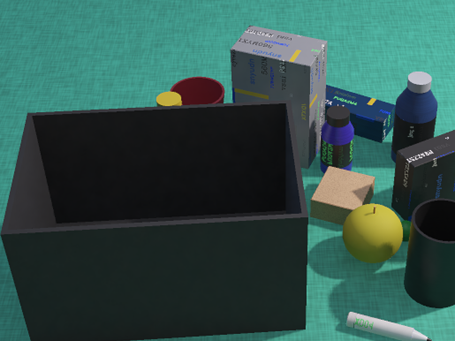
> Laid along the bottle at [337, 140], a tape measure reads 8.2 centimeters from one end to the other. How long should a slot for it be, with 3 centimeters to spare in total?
11.2 centimeters
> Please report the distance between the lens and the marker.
approx. 98.9 centimeters
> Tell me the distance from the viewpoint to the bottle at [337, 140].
approx. 116.3 centimeters
